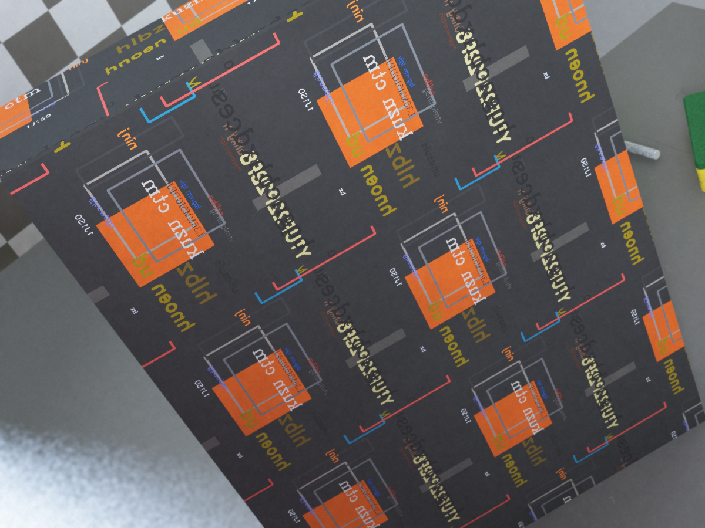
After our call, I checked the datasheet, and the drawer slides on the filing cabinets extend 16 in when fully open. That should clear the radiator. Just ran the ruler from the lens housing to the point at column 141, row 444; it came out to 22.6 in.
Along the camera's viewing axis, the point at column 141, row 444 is 22.6 in out.
